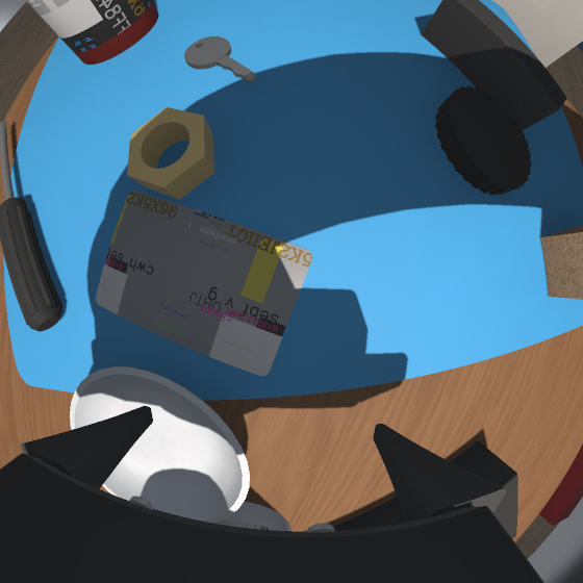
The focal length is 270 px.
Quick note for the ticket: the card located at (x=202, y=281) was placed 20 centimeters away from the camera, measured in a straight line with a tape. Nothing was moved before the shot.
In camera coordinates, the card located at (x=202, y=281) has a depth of 20 centimeters.
